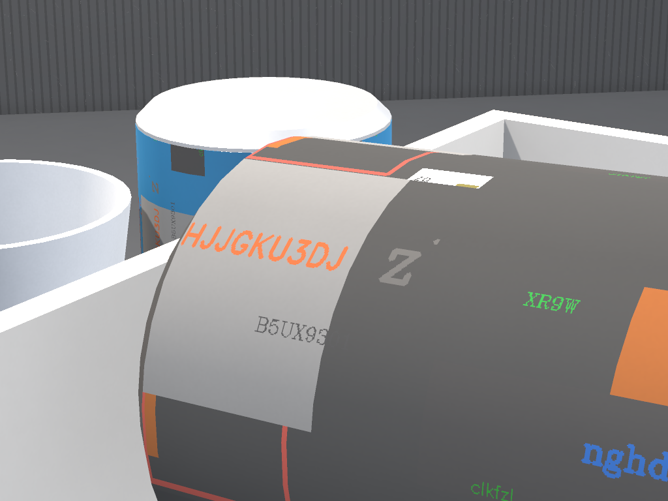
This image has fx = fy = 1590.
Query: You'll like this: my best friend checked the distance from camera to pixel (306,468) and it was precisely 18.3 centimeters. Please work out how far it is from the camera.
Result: 18.3 centimeters.
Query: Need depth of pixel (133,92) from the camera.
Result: 285 centimeters.
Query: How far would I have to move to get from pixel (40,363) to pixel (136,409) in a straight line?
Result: 2.2 centimeters.
